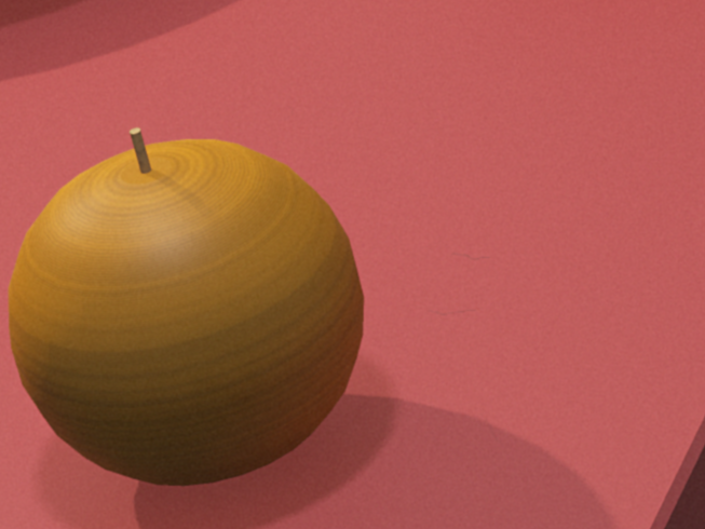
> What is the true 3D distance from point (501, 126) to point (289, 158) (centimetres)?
5.4 cm.
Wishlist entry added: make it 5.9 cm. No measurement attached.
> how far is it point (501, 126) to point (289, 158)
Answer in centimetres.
5.4 cm.
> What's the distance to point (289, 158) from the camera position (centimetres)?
121.6 cm.
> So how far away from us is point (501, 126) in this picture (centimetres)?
120.5 cm.
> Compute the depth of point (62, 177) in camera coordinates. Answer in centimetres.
123.5 cm.
